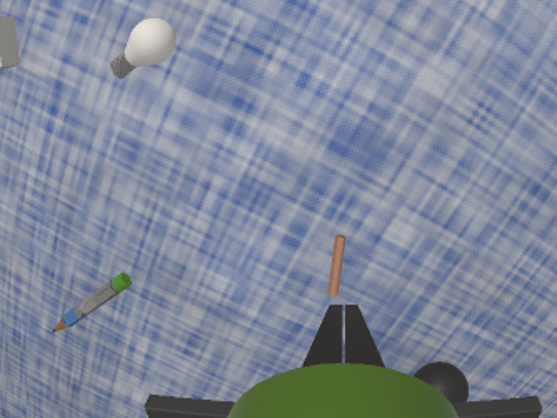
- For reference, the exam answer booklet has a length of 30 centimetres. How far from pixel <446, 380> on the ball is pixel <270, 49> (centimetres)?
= 22.8
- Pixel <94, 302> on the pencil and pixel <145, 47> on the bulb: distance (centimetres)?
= 17.8
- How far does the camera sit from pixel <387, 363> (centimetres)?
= 28.8
